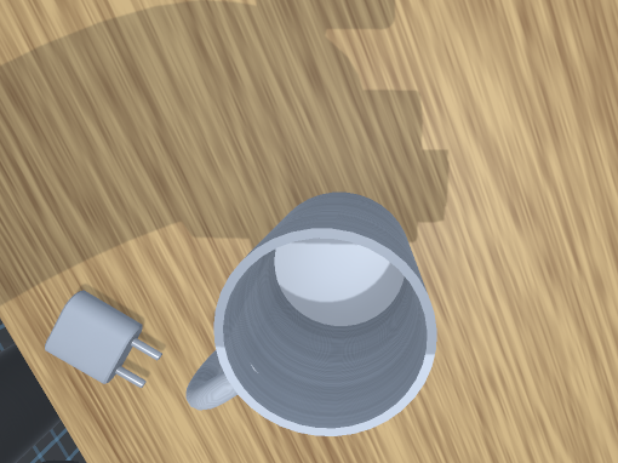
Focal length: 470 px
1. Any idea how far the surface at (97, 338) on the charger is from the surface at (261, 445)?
10.4 centimeters
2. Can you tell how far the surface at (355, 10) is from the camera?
20.7 centimeters
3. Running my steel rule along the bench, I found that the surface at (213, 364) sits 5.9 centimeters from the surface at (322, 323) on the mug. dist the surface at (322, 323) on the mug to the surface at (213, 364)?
5.9 centimeters
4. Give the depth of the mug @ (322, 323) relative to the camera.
23.6 centimeters
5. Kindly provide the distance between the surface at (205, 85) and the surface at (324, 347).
13.3 centimeters
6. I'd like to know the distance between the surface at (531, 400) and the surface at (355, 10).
21.1 centimeters
